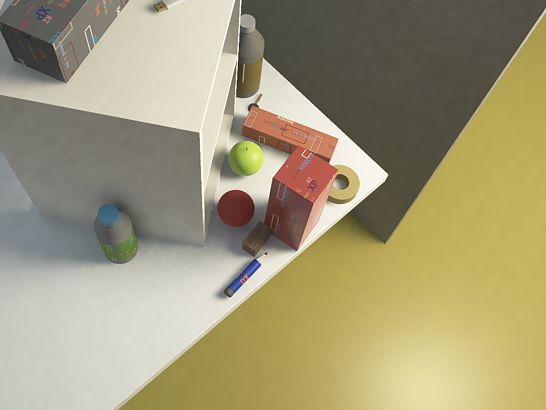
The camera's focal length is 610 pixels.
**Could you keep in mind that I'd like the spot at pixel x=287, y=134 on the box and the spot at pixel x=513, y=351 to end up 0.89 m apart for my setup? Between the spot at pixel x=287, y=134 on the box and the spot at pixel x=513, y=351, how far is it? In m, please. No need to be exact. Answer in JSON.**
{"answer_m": 1.14}

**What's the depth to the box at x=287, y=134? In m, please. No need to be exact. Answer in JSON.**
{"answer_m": 1.11}

